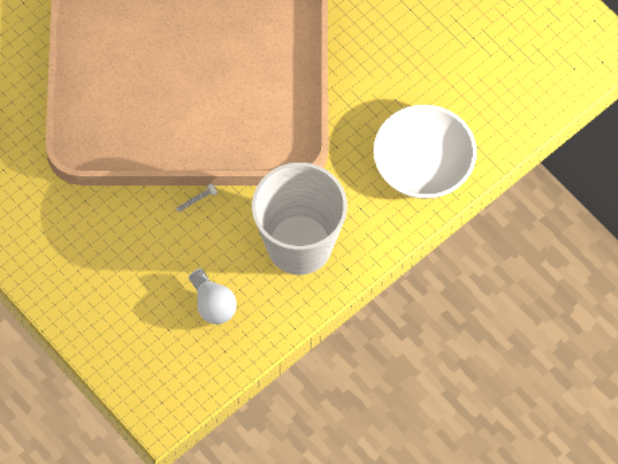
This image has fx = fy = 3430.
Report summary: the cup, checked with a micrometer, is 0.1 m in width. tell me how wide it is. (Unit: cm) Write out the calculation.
True span = 10.0 cm (your figure)
Answer: 10.0 cm
